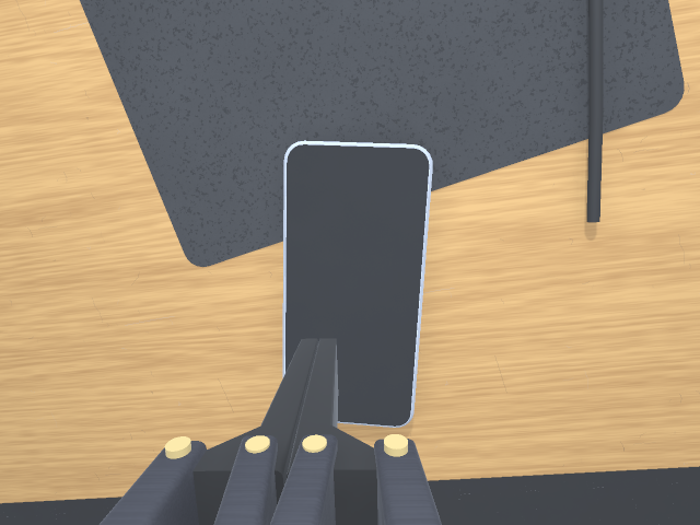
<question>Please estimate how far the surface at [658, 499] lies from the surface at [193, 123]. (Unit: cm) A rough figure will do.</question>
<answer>153 cm</answer>
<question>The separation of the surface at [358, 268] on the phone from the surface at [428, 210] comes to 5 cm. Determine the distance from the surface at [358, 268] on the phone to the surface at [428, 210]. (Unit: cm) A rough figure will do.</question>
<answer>5 cm</answer>
